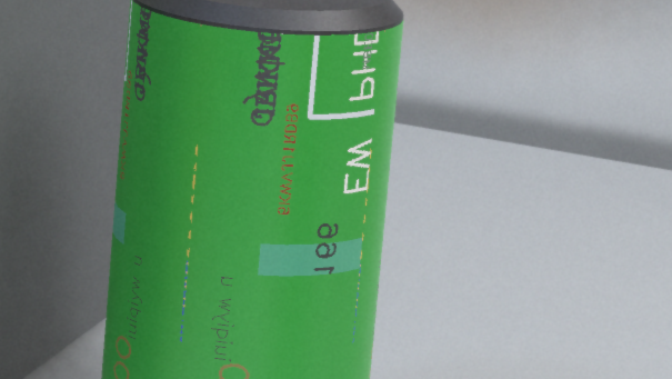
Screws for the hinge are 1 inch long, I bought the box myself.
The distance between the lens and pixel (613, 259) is 45.7 inches.
